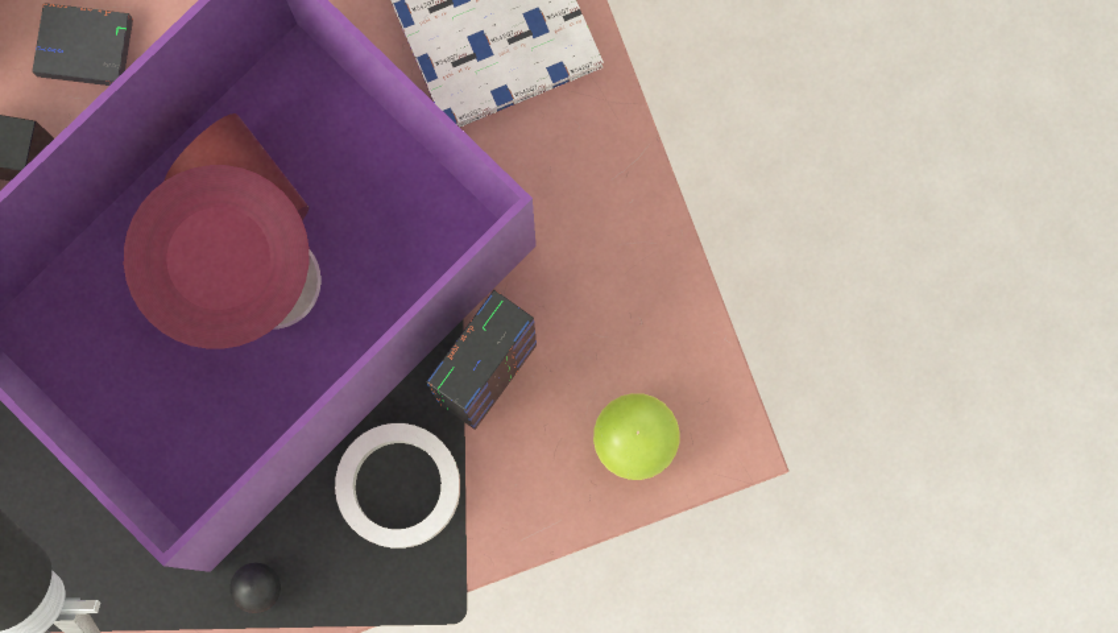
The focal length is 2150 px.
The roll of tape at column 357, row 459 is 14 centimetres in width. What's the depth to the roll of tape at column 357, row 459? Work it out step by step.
Actual size = 14.0 cm (your figure)
Edge pixels: (335, 485), (459, 485)
Size in the image = 459 - 335 = 124 px
Depth = focal length * actual size / size in the image = 2150 * 14.0 / 124 = 242.7 cm
